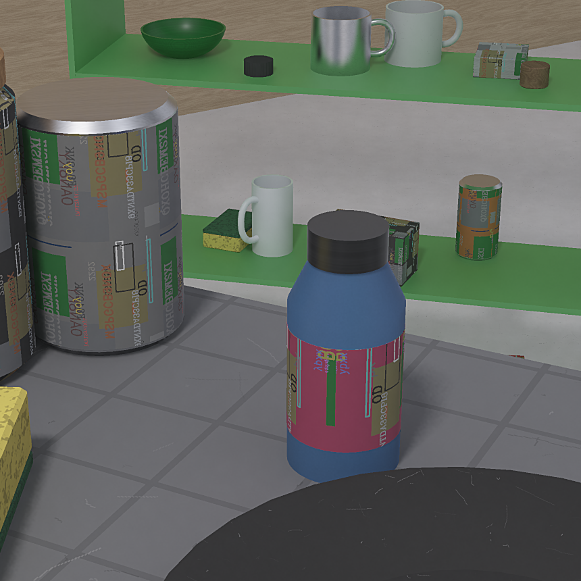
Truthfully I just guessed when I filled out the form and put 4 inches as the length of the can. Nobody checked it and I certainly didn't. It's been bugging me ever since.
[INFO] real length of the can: 5 inches
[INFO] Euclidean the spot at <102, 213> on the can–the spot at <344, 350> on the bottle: 6 inches
